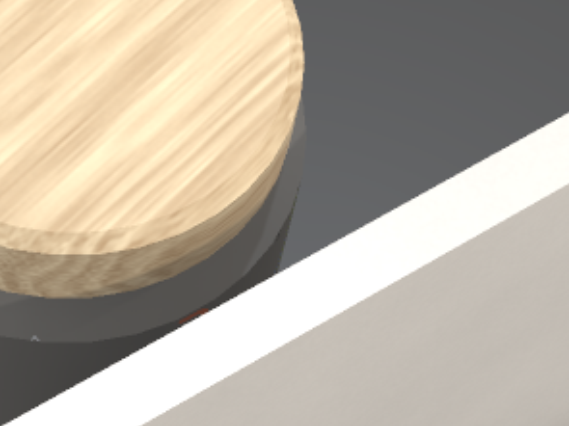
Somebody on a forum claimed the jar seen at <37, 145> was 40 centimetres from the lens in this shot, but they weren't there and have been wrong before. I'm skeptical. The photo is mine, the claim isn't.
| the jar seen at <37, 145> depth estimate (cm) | 32.5 |
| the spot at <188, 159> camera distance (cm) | 32.7 |
